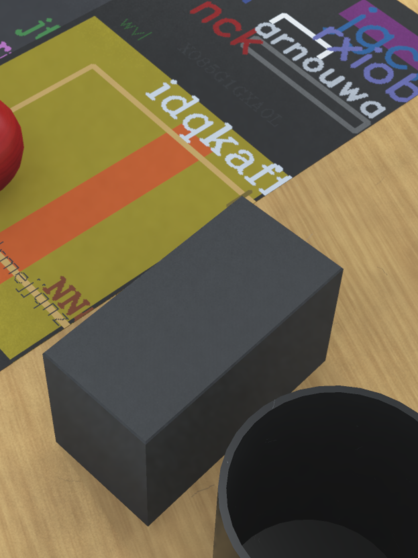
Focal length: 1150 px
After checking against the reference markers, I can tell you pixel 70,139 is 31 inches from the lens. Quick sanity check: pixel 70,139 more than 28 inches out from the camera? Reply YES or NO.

YES

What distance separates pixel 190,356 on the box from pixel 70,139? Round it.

Going straight from pixel 190,356 on the box to pixel 70,139 covers 10 inches.

